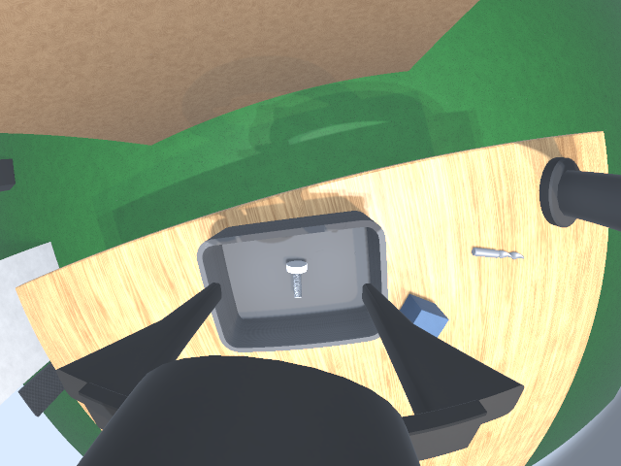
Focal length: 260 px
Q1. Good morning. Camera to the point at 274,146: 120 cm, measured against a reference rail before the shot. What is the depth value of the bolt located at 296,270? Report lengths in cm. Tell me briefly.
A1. 29 cm.

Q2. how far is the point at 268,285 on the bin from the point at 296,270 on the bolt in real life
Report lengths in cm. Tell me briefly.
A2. It comes to 5 cm.

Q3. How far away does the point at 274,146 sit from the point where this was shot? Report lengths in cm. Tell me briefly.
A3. It's 120 cm, as stated.

